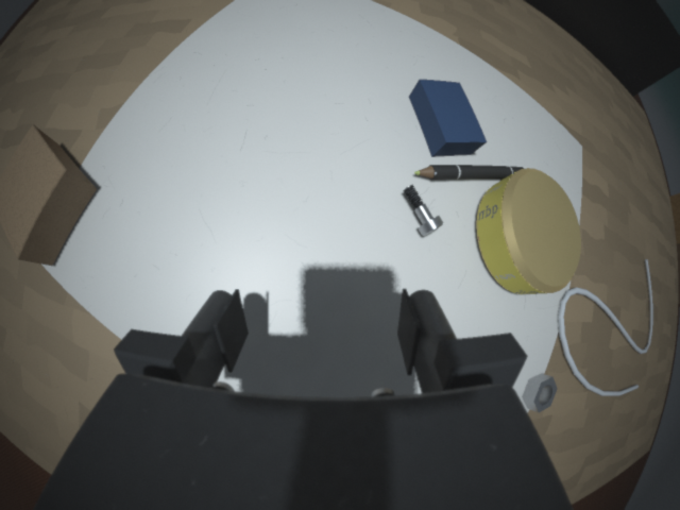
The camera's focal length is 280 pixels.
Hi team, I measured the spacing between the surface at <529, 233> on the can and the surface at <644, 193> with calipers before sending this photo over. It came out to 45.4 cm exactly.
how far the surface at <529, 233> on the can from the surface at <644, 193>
45.4 cm.

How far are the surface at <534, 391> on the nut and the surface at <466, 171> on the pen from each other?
19.2 cm.

